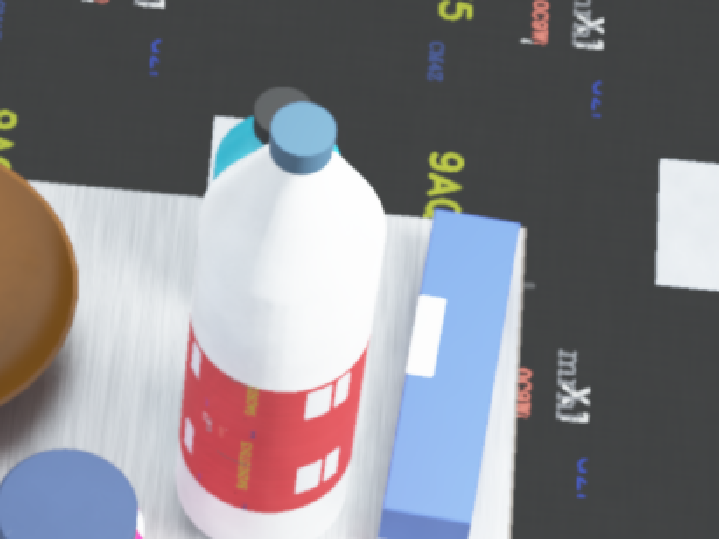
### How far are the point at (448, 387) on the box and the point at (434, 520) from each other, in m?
Roughly 0.08 m in a straight line.

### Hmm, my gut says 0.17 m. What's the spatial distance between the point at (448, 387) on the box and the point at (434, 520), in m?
Just about 0.08 m.

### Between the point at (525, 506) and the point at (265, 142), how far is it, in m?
Straight line: 1.12 m.

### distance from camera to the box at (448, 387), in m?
About 2.42 m from the camera.

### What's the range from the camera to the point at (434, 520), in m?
I'd say 2.38 m.

